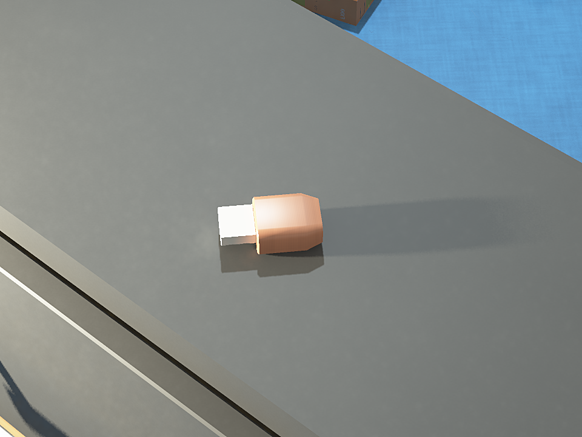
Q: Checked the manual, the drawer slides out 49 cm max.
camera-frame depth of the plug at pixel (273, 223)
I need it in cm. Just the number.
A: 50.5
